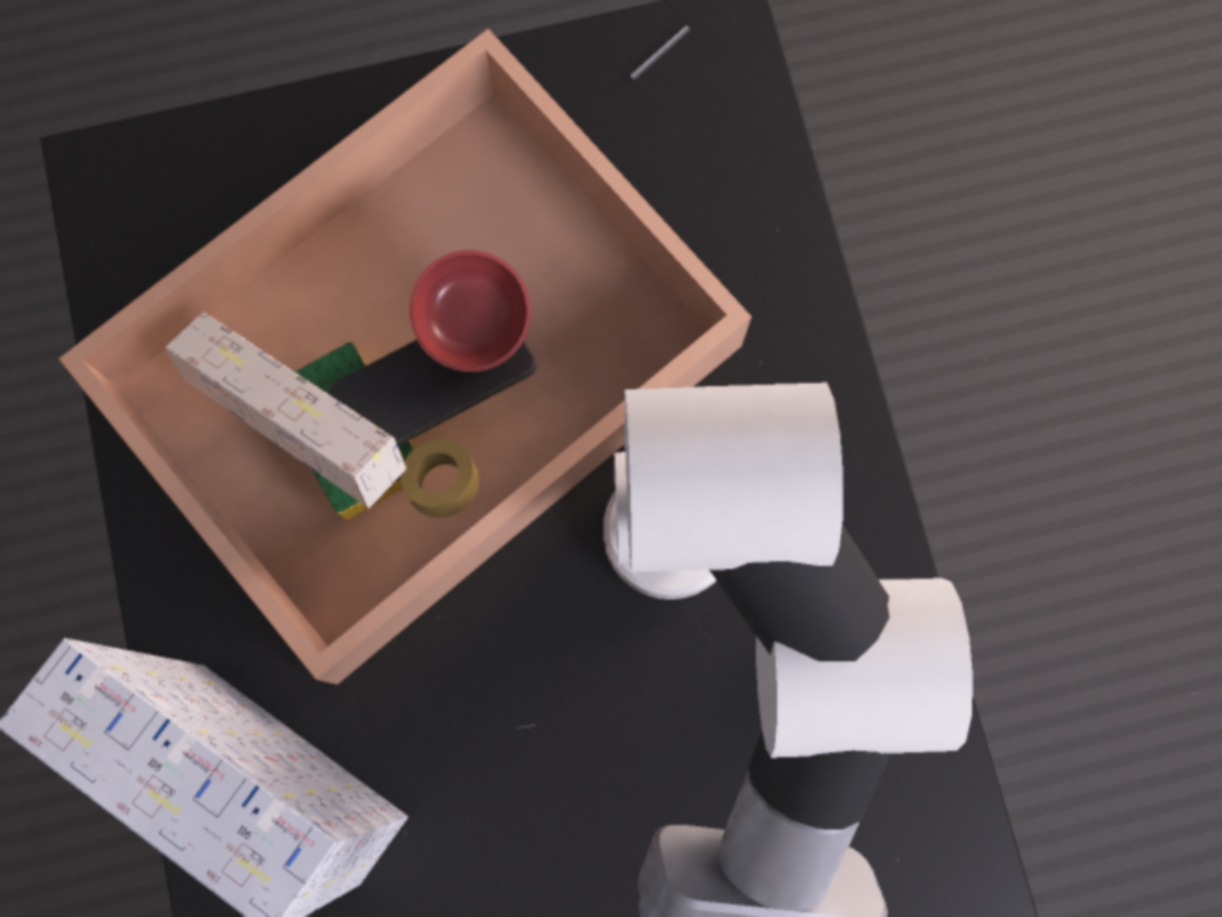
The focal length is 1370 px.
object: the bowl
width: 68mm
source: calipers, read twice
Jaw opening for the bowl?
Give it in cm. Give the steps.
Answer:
Real size = 6.8 cm (from the question)
Answer: 6.8 cm
